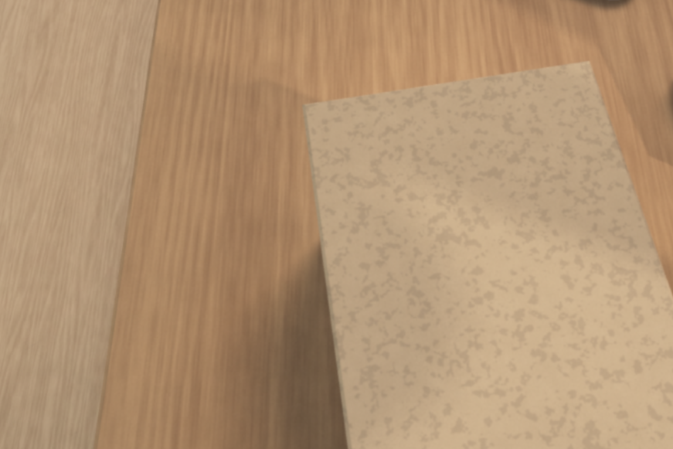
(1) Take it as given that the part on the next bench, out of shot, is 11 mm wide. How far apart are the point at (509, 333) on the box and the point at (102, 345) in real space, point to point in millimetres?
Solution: 826 mm.
